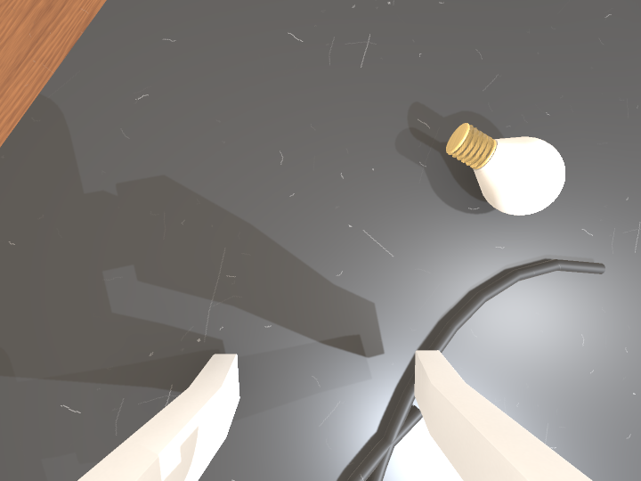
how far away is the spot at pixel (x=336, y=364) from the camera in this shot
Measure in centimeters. 16.2
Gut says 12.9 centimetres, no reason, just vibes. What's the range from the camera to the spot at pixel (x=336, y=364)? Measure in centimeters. 16.2
